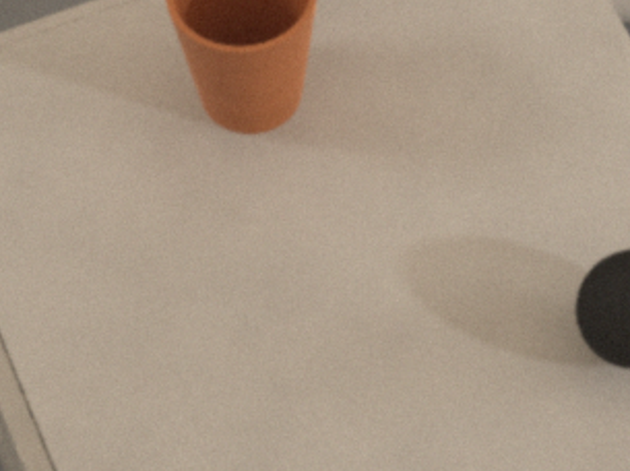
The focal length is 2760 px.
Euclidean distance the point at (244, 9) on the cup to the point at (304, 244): 4.5 inches
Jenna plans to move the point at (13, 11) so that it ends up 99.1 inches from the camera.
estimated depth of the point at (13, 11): 62 inches
